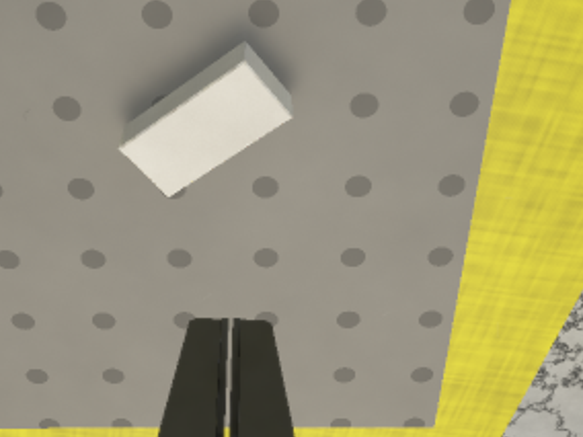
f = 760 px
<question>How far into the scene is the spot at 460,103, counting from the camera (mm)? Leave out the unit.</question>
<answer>285</answer>
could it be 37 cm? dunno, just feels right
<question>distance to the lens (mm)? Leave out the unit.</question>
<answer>285</answer>
